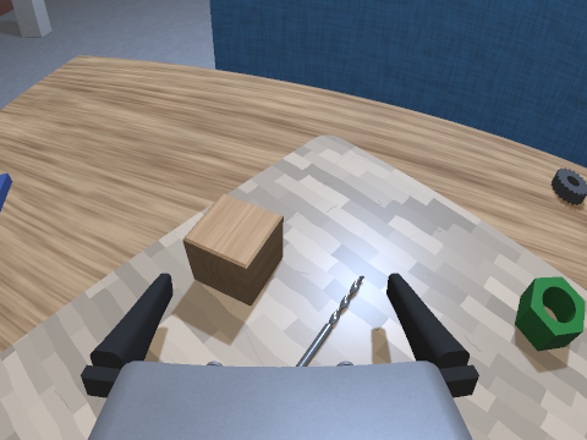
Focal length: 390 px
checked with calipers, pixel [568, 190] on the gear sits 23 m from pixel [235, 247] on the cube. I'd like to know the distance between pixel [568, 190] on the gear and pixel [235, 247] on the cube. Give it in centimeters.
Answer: 23 m can't be right. It looks like about 22.6 cm.
